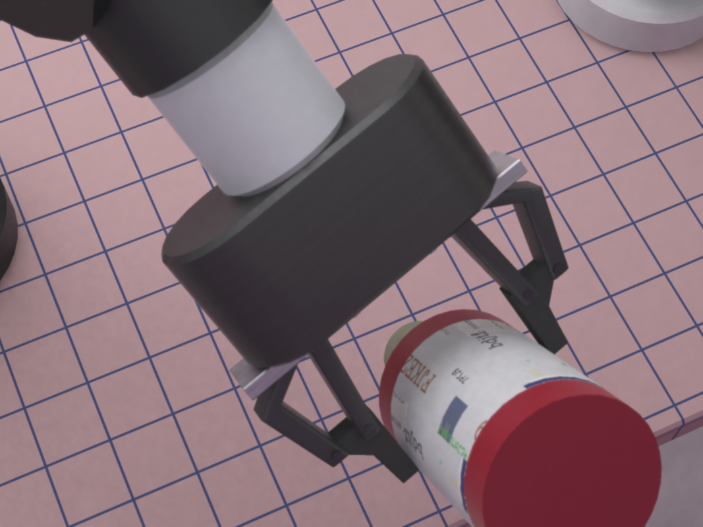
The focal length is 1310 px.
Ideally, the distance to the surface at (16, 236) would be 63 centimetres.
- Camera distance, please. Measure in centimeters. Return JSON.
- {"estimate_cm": 69.5}
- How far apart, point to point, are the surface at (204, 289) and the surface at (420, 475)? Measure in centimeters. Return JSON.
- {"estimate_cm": 25.1}
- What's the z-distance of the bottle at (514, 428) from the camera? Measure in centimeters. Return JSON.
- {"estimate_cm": 41.5}
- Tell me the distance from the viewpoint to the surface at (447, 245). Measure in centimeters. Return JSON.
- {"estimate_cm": 70.4}
